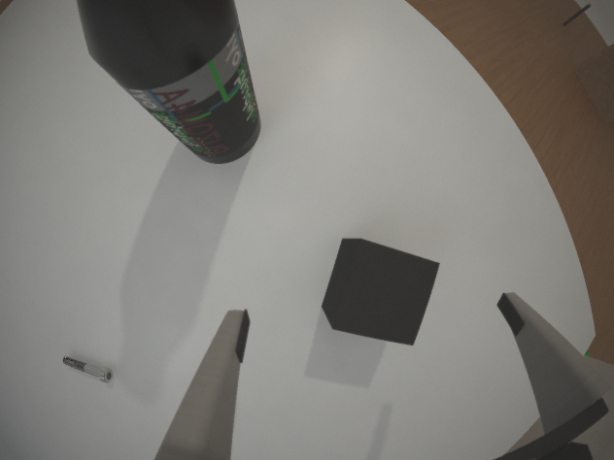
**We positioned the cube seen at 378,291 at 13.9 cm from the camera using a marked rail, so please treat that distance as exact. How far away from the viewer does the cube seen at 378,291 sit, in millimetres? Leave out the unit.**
139

